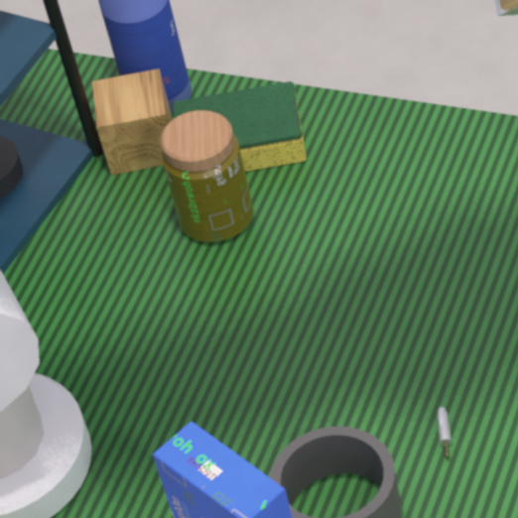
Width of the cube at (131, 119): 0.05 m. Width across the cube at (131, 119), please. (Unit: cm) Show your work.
Real size: about 5.0 cm (given)
There's nothing to calculate: the width is 5.0 cm.
